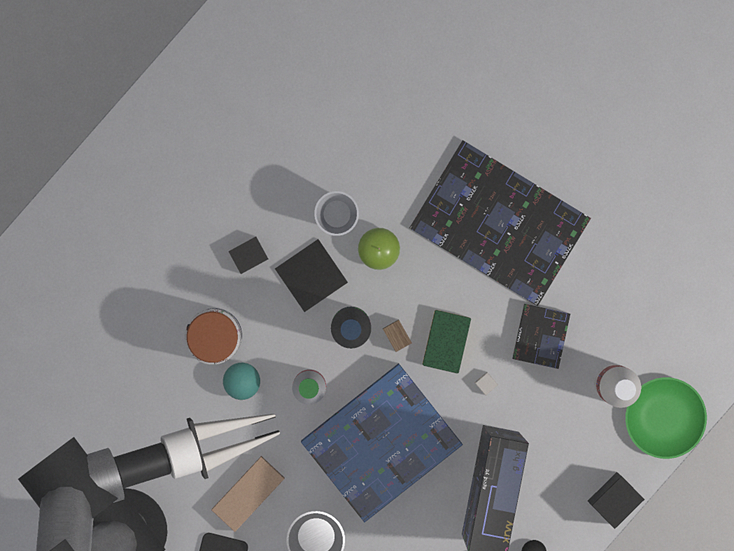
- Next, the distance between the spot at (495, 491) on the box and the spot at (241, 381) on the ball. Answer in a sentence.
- The straight-line distance between the spot at (495, 491) on the box and the spot at (241, 381) on the ball is 0.48m.
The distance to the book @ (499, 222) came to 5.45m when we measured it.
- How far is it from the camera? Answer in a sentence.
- The distance between the lens and the book @ (499, 222) is 5.45m.
